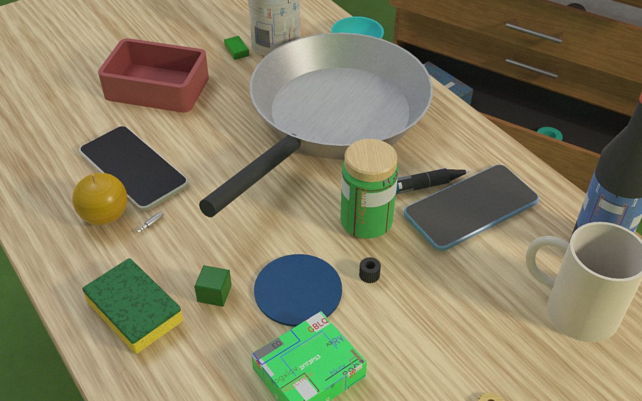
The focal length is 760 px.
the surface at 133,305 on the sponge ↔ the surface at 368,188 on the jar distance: 27.2 cm
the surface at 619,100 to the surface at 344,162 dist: 117 cm
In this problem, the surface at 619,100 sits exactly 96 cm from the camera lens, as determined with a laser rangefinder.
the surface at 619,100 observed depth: 96 cm
